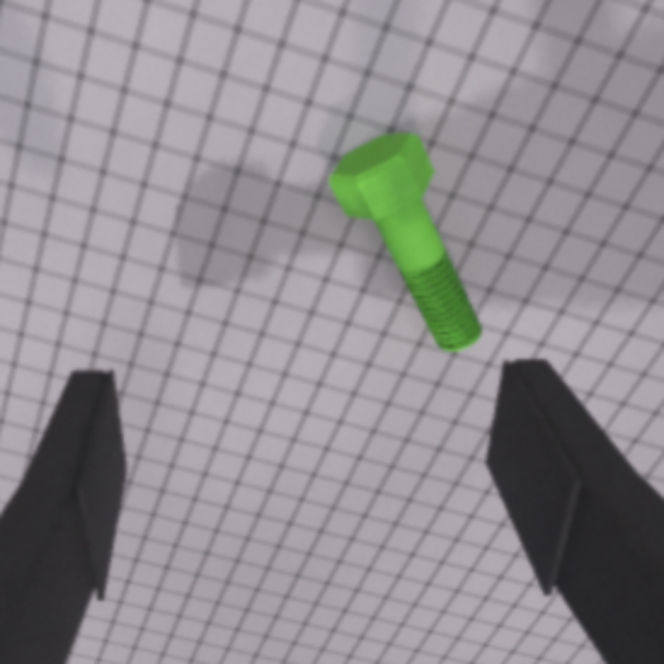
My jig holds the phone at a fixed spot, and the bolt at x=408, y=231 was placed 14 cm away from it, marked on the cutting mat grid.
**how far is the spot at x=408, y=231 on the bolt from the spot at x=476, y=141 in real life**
2.5 cm

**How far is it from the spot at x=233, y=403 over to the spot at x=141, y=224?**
Straight line: 5.1 cm.

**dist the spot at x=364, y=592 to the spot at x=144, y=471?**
It comes to 7.4 cm.

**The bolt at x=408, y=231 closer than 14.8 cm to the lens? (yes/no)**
yes

